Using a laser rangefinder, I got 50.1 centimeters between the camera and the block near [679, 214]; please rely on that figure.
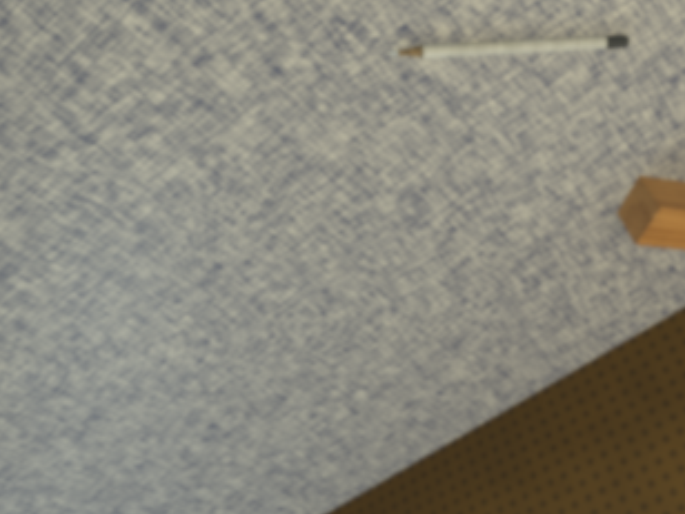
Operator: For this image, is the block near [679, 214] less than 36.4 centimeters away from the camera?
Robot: no
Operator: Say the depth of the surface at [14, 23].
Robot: 38.7 centimeters
